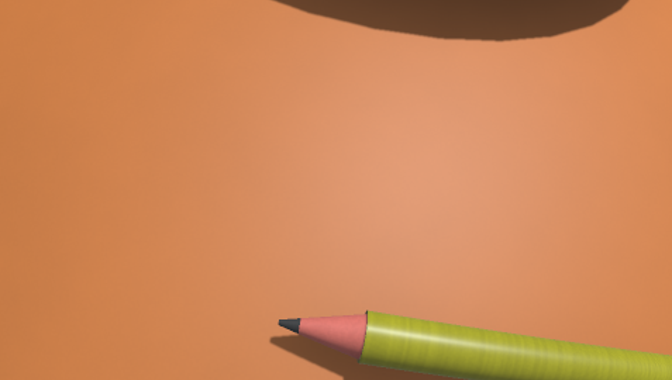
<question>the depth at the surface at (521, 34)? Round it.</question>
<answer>18 centimetres</answer>
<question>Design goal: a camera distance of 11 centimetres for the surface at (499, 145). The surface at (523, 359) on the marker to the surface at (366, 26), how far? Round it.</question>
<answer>11 centimetres</answer>
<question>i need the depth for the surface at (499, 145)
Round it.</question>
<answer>16 centimetres</answer>
